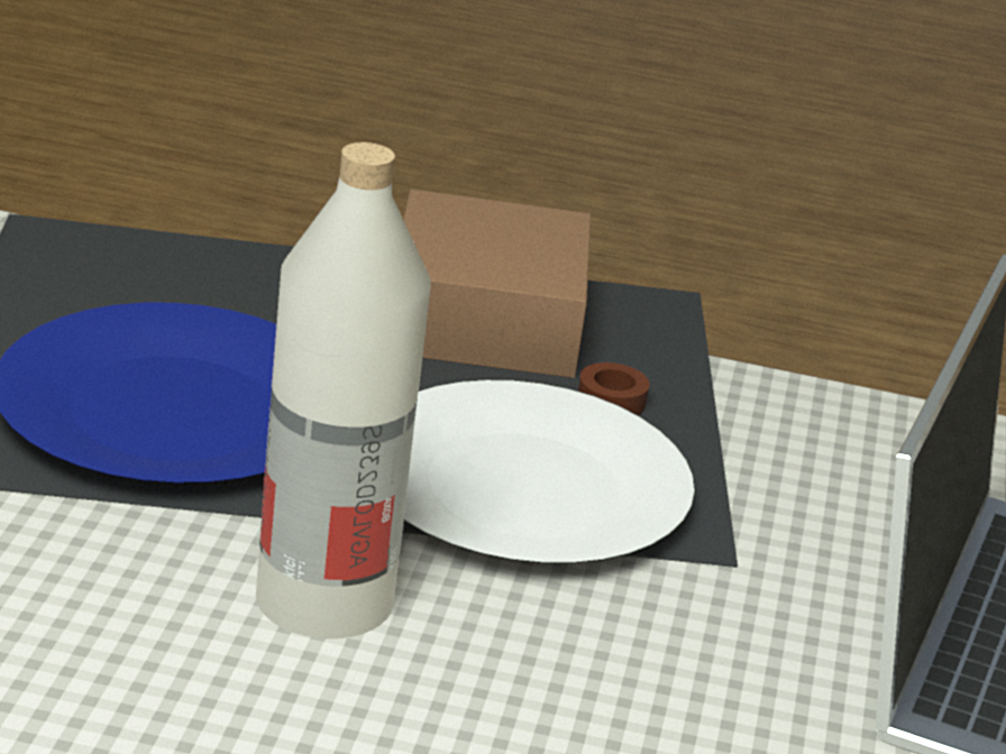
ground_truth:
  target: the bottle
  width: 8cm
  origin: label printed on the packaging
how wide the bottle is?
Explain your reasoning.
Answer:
Real size = 8.0 cm (as stated)
There's nothing to calculate: the width is 8.0 cm.
